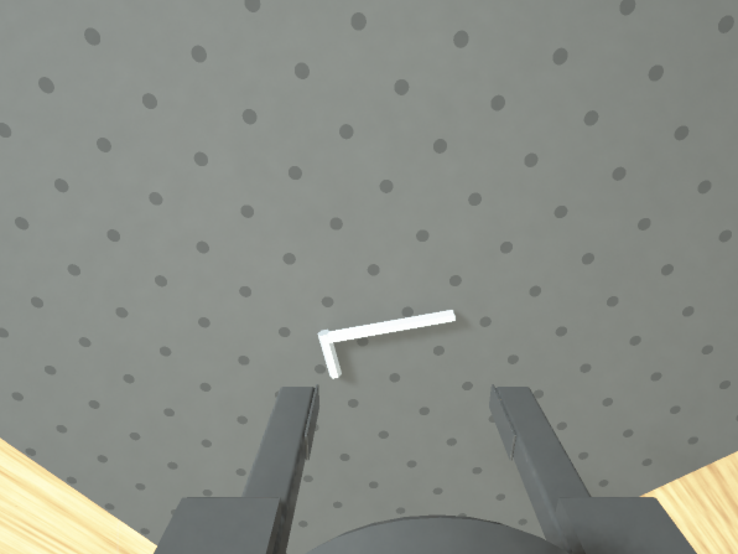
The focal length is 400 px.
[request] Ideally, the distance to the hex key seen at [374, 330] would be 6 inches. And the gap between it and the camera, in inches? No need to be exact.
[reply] 7
